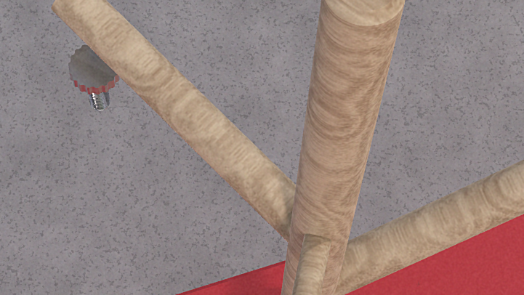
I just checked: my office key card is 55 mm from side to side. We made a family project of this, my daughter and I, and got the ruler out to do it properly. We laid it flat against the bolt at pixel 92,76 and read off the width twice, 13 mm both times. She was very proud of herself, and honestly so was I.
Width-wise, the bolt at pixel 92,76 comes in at 13 mm.
